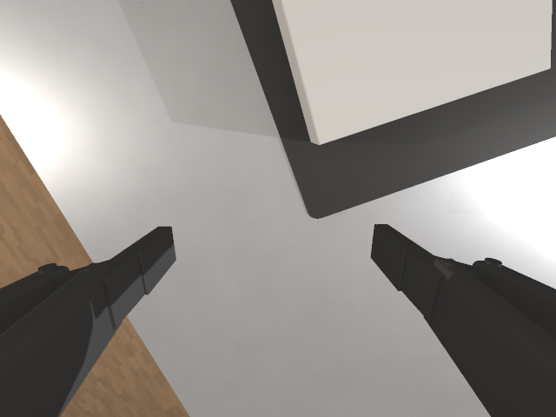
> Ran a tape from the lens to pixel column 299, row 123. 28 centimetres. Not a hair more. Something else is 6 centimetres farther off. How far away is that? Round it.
34 centimetres
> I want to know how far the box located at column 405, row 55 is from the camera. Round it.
around 20 centimetres
